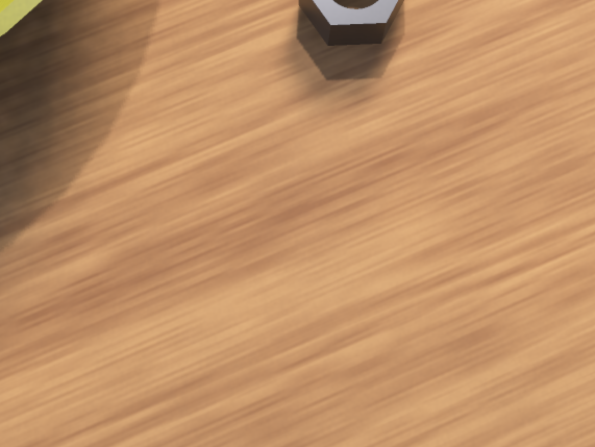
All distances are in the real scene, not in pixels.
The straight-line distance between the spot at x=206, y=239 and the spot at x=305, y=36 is 4 cm.
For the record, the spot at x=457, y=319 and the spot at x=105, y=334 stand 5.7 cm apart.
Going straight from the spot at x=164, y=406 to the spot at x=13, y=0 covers 6.7 cm.
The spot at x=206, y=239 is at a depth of 22.3 cm.
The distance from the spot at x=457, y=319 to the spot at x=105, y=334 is 5.7 cm.
